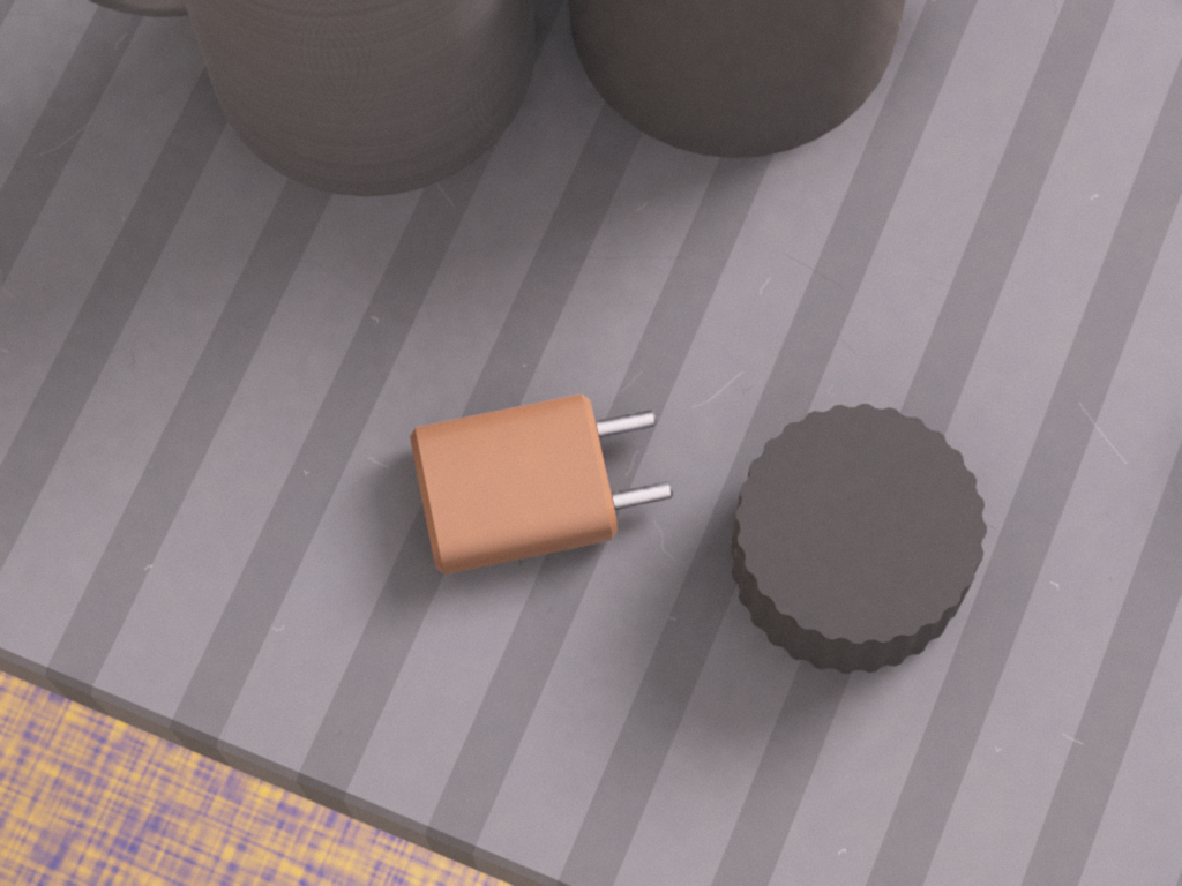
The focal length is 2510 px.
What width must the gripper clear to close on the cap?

~5.8 centimetres.

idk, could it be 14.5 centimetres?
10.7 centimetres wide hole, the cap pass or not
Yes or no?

Yes.

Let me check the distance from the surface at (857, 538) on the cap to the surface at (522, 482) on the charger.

~8.2 centimetres.

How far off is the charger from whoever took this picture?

~60.8 centimetres.

